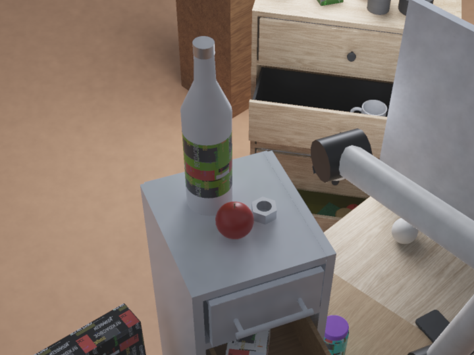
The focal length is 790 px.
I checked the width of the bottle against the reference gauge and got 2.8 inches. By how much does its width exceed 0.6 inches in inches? 2.2 inches
